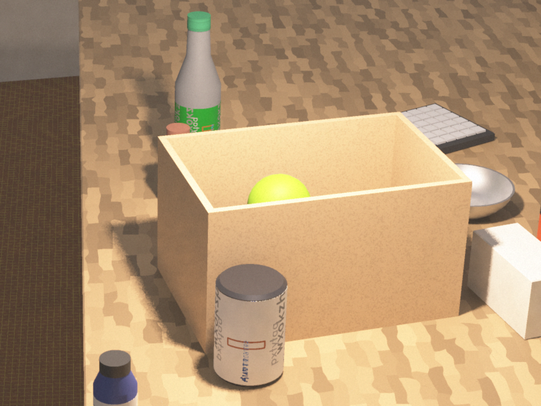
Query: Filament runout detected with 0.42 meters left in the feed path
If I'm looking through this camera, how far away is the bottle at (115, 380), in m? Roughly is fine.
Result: 1.4 meters
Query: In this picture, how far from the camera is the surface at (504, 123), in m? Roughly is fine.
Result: 2.2 meters
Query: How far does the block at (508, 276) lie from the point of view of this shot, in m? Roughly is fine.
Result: 1.7 meters
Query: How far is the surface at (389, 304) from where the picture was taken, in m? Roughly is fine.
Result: 1.7 meters
